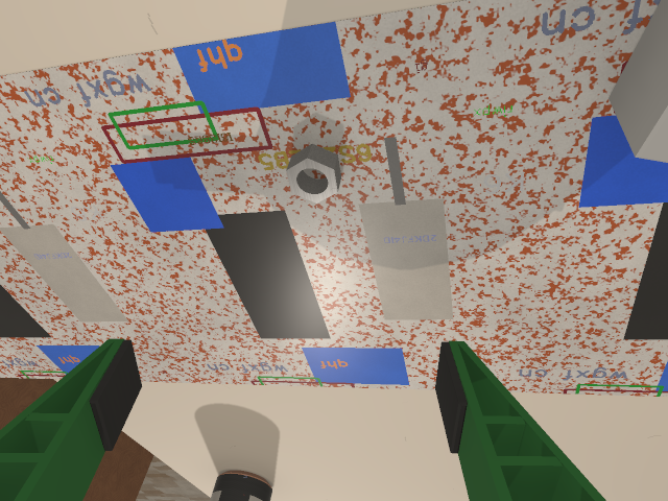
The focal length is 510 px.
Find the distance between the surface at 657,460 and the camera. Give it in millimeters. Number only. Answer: 332
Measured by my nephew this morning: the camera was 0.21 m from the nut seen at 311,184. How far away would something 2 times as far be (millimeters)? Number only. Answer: 420
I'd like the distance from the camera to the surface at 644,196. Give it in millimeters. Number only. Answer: 194
